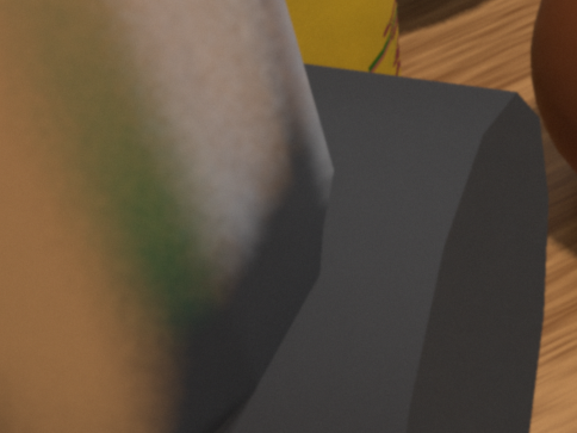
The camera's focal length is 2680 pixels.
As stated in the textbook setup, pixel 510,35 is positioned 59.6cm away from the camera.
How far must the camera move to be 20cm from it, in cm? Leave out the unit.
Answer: 39.6
